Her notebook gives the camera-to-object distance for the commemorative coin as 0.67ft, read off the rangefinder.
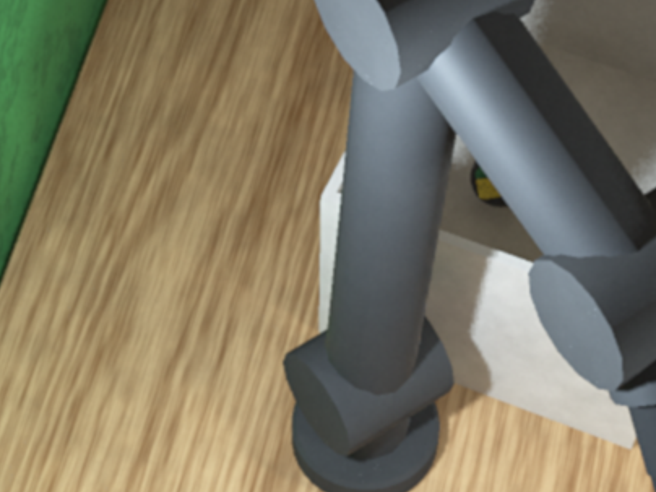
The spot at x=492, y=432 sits 7ft from the camera.
